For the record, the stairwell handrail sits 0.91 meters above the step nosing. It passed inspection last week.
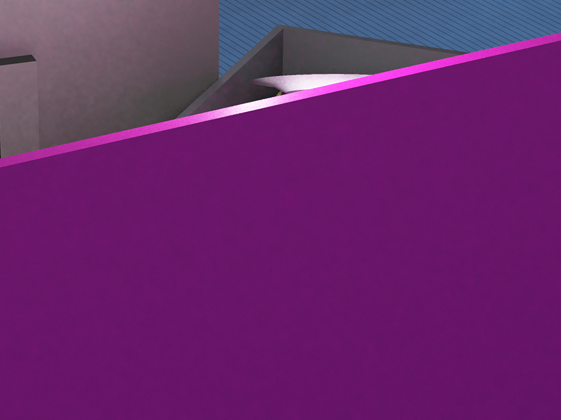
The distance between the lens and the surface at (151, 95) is 3.5 meters.
